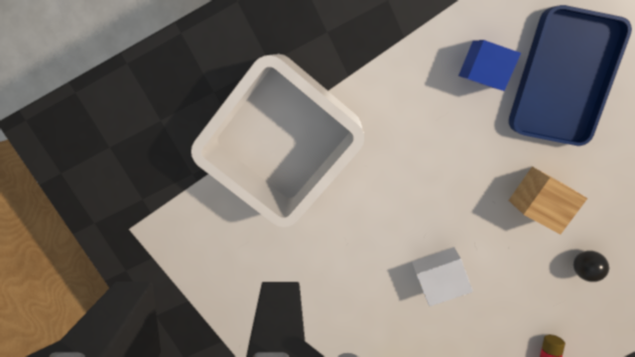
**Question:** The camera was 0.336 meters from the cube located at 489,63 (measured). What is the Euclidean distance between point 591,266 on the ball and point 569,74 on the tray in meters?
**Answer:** 0.155 meters.

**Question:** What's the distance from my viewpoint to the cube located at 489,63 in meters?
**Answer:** 0.336 meters.

